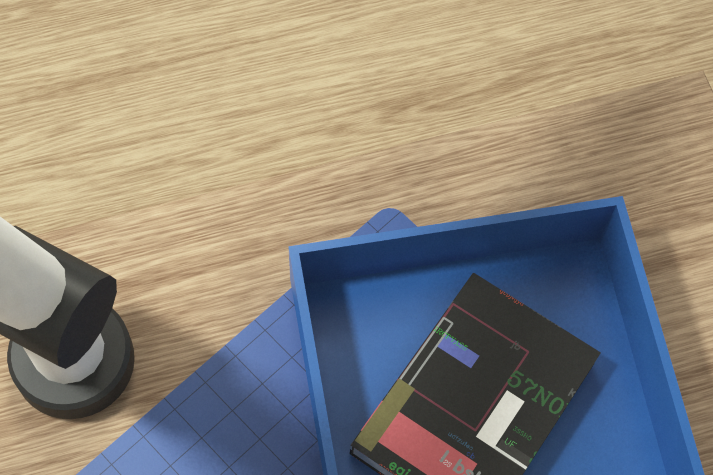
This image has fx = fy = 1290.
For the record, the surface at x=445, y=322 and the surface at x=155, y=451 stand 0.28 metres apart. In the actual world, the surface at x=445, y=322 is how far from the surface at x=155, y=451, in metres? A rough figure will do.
0.28 metres
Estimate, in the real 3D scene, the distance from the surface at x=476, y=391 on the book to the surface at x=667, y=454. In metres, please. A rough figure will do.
0.17 metres
